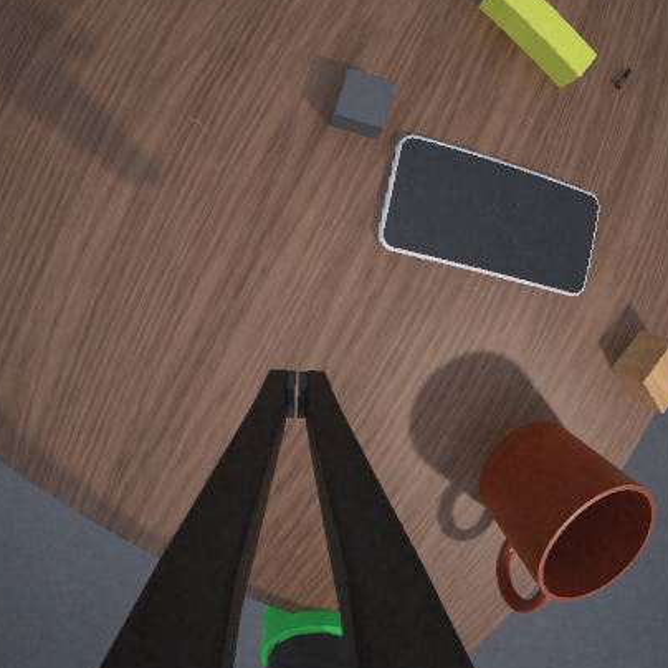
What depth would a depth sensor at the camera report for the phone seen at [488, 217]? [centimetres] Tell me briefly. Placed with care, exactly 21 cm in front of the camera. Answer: The camera is 21 cm from the phone seen at [488, 217].
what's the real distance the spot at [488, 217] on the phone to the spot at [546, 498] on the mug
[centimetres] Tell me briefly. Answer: 13.7 cm
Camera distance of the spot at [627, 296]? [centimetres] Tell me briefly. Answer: 23.1 cm.
